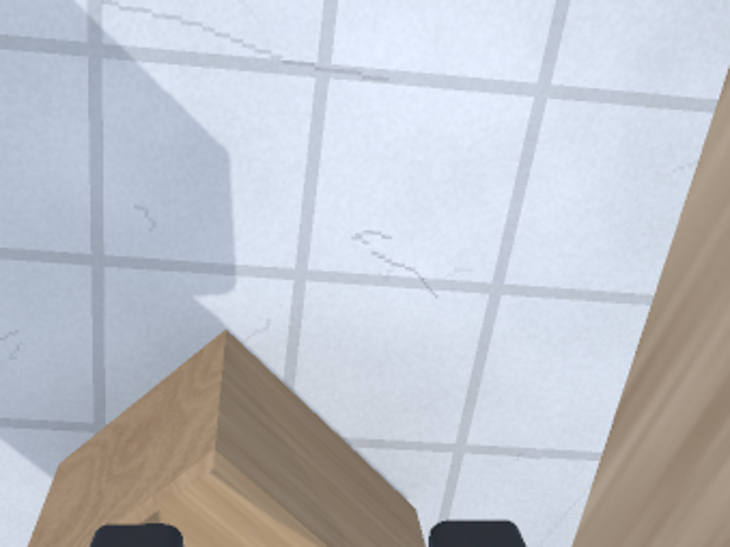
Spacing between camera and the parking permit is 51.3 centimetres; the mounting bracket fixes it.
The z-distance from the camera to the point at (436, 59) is 9.7 centimetres.
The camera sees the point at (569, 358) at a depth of 11.9 centimetres.
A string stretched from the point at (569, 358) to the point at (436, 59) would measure 5.1 centimetres.
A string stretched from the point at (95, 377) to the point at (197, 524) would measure 3.5 centimetres.
